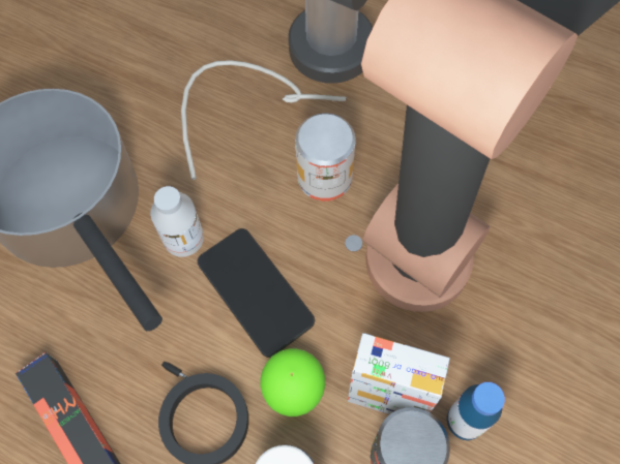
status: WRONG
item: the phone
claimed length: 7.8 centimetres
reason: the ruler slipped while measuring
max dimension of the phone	15.8 centimetres
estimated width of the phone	7.6 centimetres
